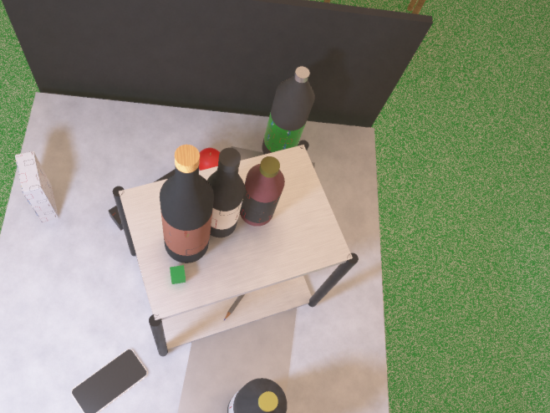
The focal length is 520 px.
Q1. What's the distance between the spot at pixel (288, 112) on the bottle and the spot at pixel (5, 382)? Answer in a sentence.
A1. The distance is about 82.9 cm.

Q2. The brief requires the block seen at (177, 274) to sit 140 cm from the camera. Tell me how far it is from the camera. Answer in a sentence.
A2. Its depth is about 84.8 cm.

